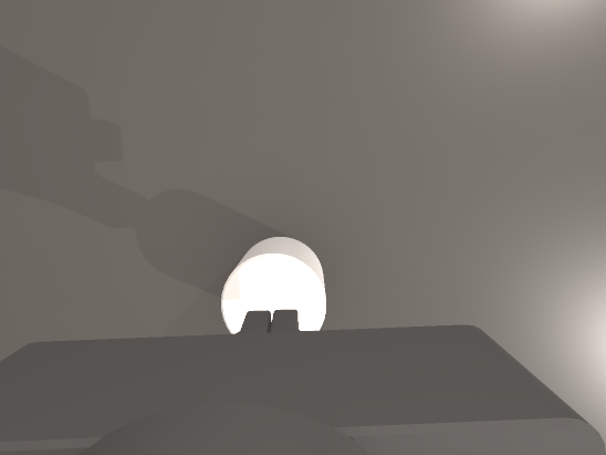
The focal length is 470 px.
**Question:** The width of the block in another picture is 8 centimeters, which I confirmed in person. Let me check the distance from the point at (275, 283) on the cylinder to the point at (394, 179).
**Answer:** 7.5 centimeters

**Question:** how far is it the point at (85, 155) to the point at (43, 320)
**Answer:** 8 centimeters

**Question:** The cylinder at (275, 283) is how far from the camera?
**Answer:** 17.1 centimeters

